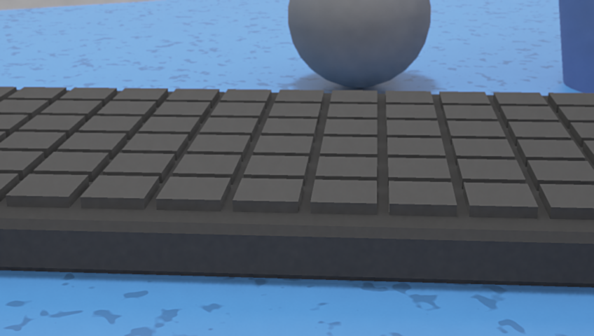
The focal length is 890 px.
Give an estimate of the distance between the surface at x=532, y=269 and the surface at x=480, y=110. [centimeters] roughly 9.6 cm
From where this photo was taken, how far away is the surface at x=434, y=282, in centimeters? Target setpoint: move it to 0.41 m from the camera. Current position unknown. 21.1 cm.
